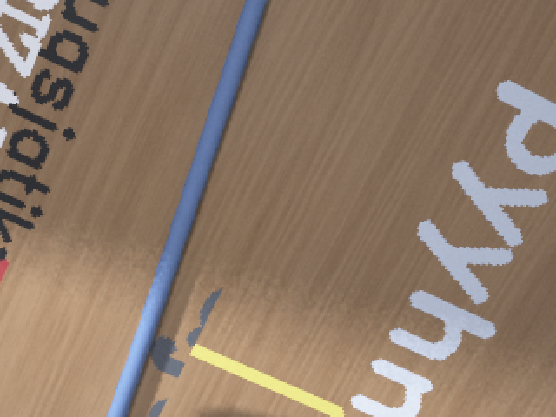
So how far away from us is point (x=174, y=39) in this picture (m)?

0.125 m

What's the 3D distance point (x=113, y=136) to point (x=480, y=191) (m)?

0.08 m

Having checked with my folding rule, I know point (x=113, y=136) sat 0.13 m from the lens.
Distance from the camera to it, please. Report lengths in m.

0.13 m

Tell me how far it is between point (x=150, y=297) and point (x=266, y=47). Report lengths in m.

0.06 m

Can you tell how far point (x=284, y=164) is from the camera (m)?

0.137 m

